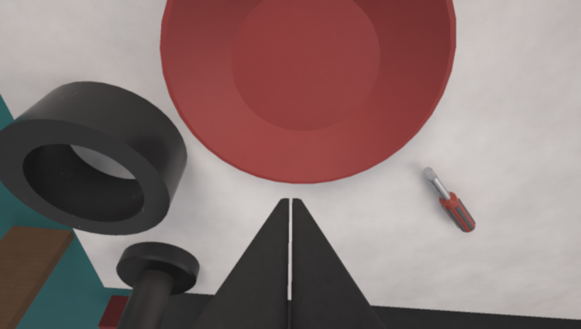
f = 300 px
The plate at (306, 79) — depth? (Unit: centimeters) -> approximately 19.9 cm
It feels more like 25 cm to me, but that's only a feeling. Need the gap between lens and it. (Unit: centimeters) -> approximately 19.9 cm
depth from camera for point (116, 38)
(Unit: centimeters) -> approximately 18.5 cm
